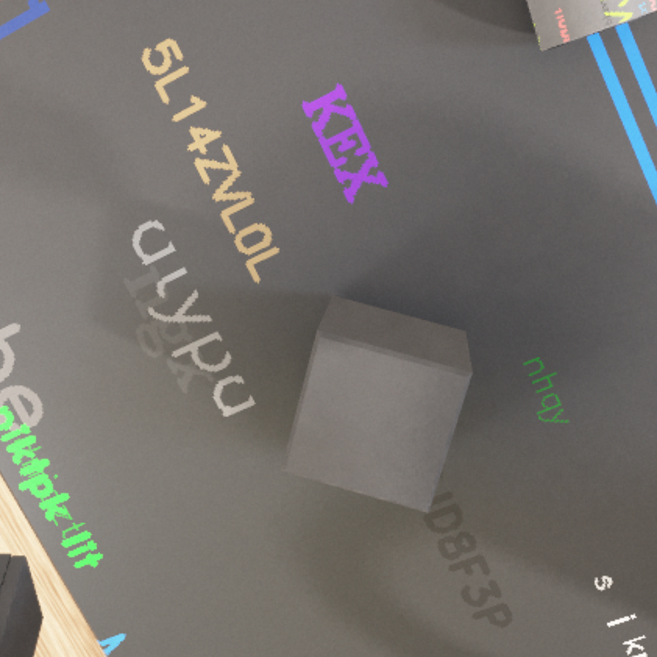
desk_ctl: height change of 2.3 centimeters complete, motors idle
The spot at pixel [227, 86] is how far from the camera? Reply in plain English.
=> The z-distance from the camera to the spot at pixel [227, 86] is 17.1 centimeters.
